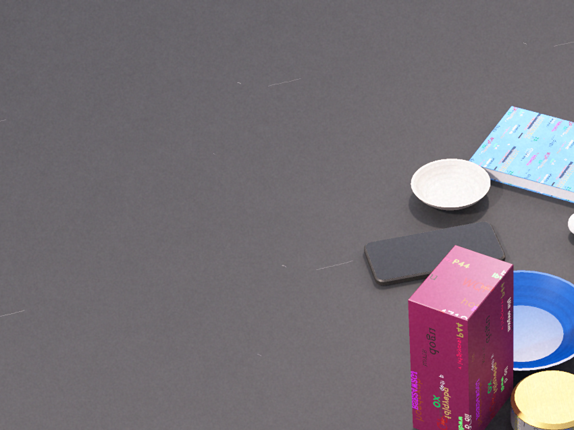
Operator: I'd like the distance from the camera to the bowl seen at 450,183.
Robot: I'd estimate 2.45m.
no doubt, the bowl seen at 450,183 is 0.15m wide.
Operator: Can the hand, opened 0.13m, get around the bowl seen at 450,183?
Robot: nope
